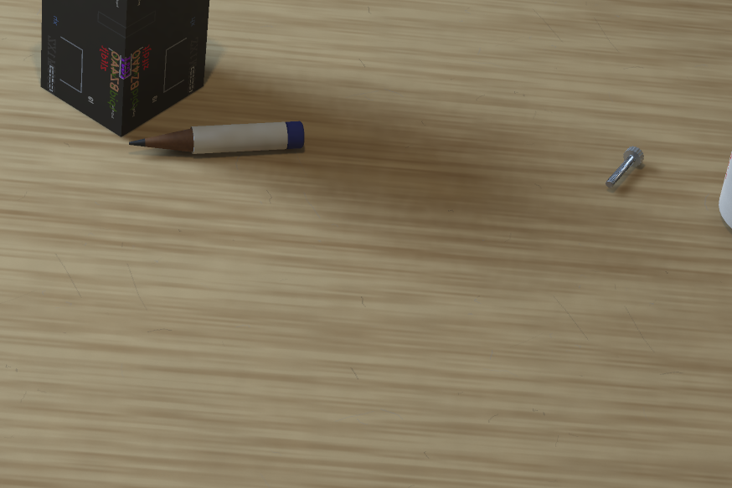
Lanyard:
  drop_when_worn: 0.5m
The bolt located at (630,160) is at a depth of 1.4m.
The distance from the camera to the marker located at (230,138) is 1.4m.
